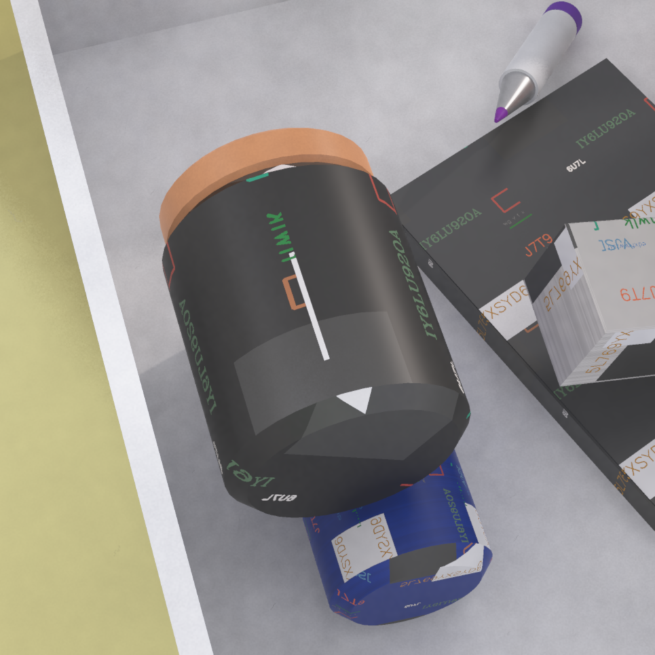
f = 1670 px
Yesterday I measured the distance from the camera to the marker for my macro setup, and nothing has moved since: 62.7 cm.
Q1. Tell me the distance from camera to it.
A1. 62.7 cm.

